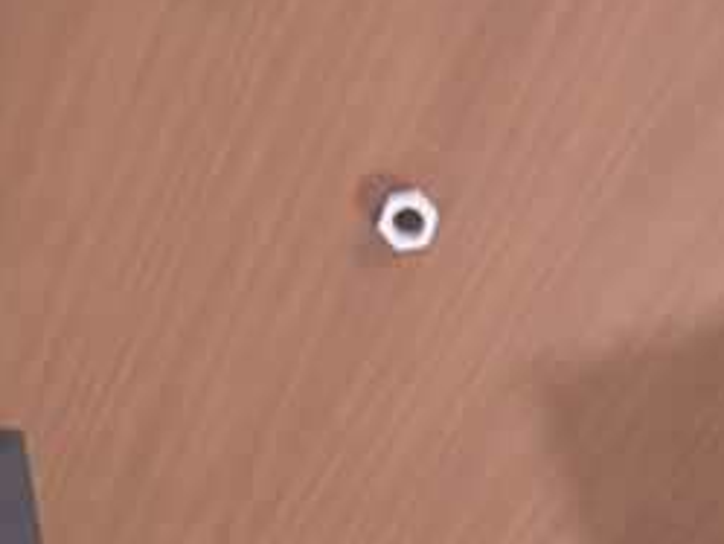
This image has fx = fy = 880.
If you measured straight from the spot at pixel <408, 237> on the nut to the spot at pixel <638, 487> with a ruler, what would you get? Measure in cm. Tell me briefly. Somewhere around 7.9 centimeters.
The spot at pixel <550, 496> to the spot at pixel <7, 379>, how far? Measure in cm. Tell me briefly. Close to 11.8 centimeters.
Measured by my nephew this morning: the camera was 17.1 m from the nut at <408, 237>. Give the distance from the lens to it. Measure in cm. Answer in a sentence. That 17.1 m doesn't fit this picture. I'd estimate 17.1 centimeters.
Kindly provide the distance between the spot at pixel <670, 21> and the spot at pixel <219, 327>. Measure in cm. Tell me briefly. ~10.6 centimeters
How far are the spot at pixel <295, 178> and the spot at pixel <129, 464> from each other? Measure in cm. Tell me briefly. Just about 7.4 centimeters.
